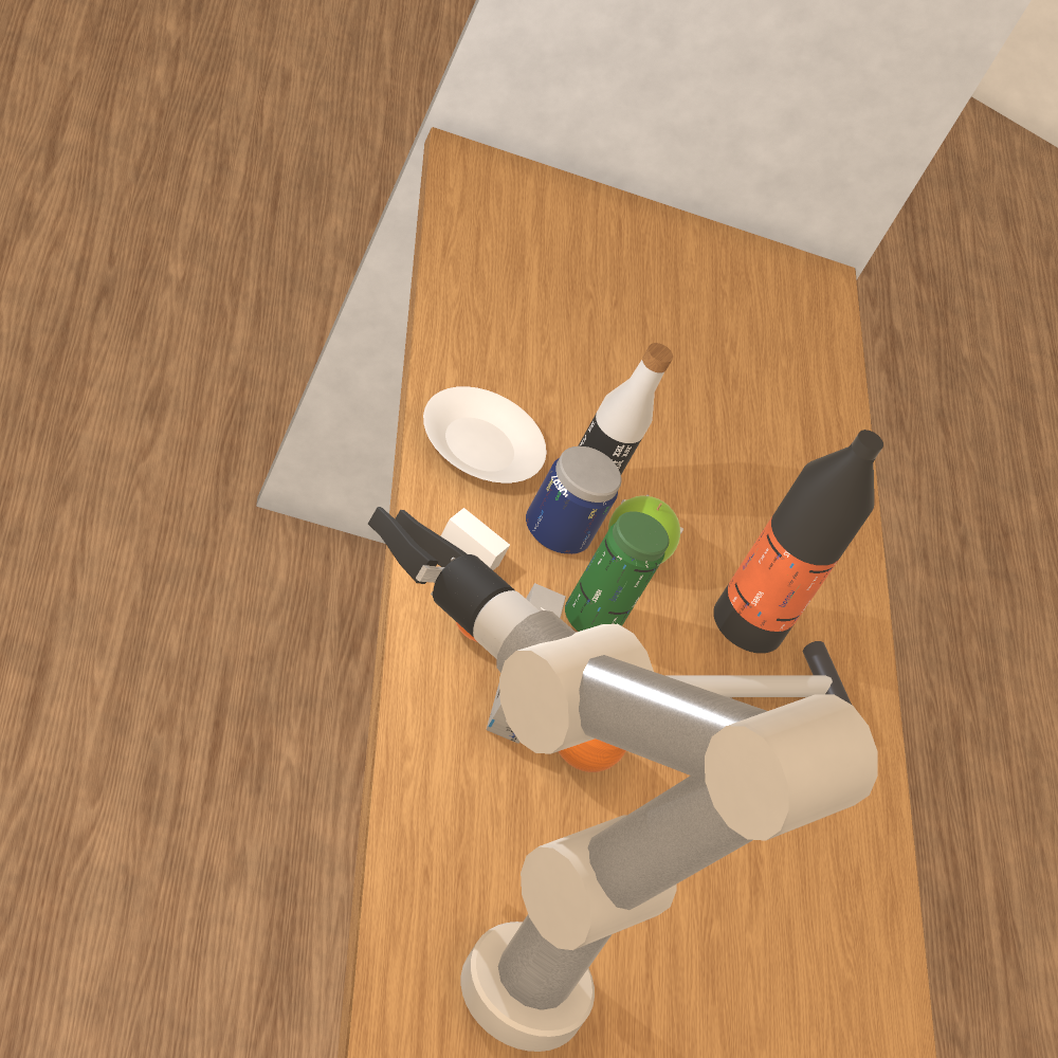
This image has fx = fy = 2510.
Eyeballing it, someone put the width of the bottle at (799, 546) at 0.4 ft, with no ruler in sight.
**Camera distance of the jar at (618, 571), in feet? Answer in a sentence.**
It's 8.9 ft away.

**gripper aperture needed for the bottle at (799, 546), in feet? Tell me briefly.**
0.3 ft or so.

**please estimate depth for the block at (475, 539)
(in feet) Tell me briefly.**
Roughly 9.1 ft.

